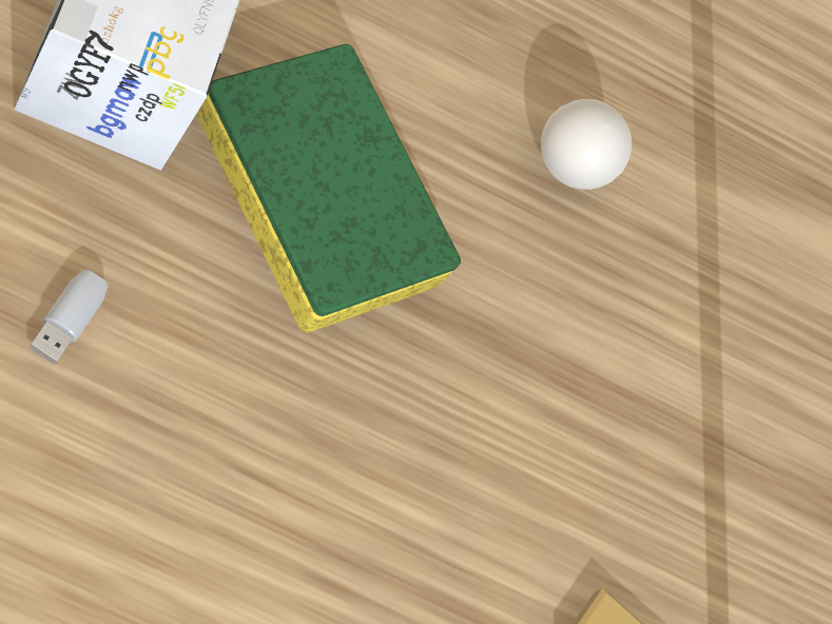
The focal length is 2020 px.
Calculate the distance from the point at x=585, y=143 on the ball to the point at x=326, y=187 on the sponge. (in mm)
121
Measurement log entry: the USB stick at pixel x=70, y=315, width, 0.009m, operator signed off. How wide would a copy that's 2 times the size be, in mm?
18
